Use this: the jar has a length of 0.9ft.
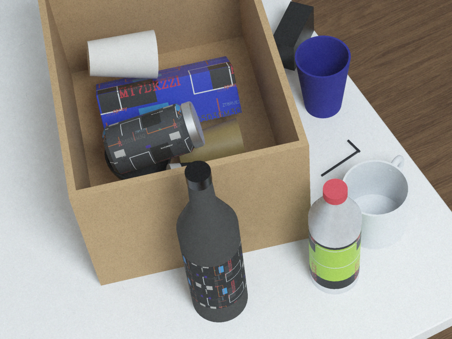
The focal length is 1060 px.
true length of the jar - 0.9ft
